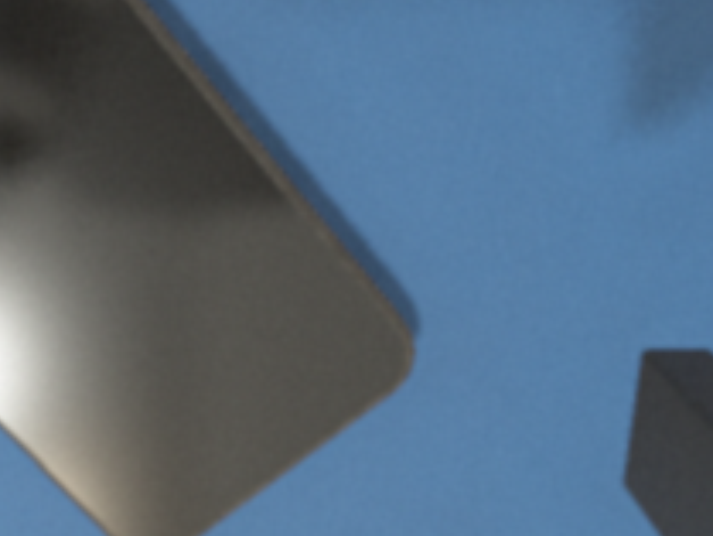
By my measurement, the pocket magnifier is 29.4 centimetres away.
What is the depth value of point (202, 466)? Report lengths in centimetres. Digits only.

18.9

